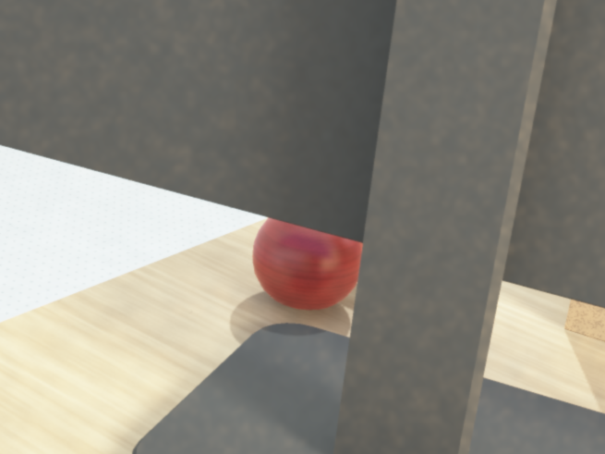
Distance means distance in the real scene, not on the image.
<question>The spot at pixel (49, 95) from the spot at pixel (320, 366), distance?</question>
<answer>0.192 meters</answer>
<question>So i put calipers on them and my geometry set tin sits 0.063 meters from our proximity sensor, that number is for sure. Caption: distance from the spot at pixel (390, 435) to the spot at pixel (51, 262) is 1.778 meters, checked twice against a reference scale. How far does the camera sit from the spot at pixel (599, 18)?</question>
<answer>0.487 meters</answer>
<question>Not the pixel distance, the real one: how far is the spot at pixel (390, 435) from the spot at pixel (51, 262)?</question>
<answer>1.778 meters</answer>
